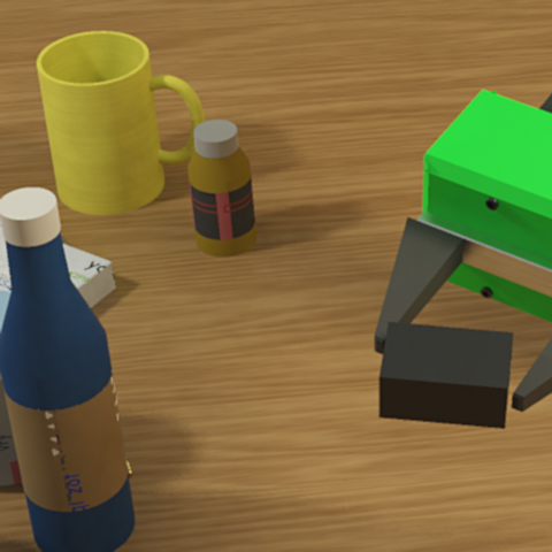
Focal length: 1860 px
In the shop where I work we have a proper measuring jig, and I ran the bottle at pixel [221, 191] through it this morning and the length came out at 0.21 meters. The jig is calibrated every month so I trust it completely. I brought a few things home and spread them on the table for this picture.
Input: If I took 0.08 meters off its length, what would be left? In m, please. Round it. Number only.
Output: 0.13
